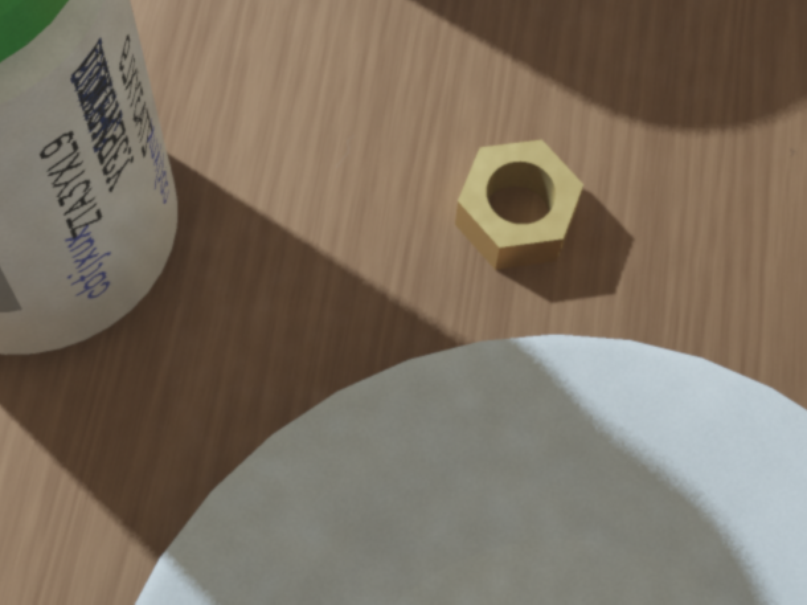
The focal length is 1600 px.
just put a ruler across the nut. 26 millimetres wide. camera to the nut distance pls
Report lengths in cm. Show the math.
Physical size ~ 2.6 cm (from the question)
Opposite edges: (465, 185), (569, 224)
Size in pixels = sqrt((569 - 465)**2 + (224 - 185)**2) = 111 px
Depth = focal length * physical size / size in pixels = 1600 * 2.6 / 111 = 37.5 cm
